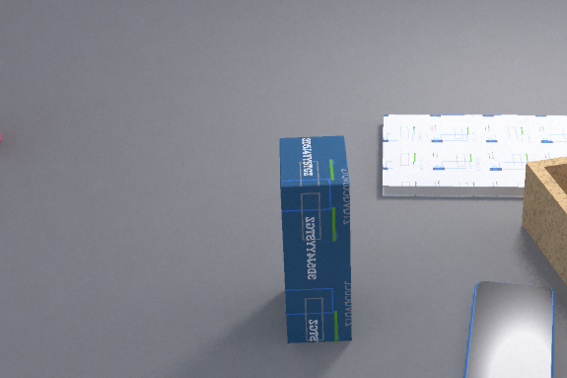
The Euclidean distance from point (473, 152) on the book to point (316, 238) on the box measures 38 cm.
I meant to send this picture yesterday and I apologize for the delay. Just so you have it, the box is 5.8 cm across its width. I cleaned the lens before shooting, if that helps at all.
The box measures 5.8 cm across.
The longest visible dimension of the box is 18.8 cm.
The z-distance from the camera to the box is 105.8 cm.
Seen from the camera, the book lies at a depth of 138.5 cm.
